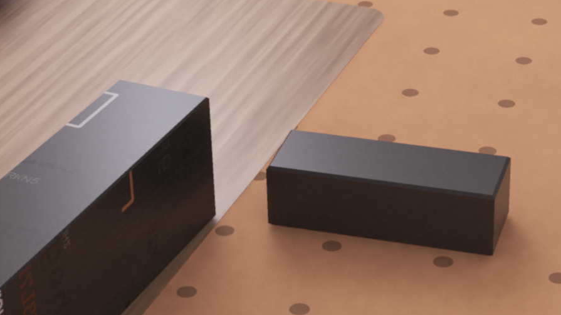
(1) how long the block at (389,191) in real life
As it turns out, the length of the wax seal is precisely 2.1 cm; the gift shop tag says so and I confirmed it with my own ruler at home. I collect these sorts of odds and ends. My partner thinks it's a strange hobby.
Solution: roughly 8.8 cm
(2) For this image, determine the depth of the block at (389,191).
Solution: roughly 59.7 cm
